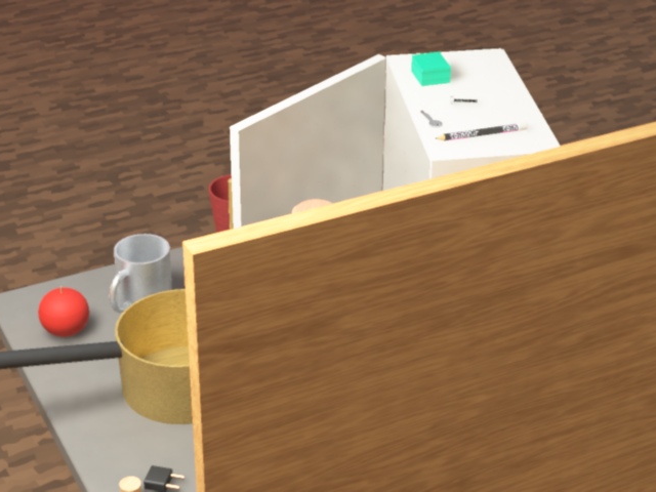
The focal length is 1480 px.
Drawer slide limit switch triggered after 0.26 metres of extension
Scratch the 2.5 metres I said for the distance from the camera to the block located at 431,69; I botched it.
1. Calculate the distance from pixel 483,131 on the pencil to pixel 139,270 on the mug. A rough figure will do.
The direct distance between pixel 483,131 on the pencil and pixel 139,270 on the mug works out to 0.5 metres.
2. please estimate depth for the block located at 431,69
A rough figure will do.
The block located at 431,69 is at a depth of 2 metres.
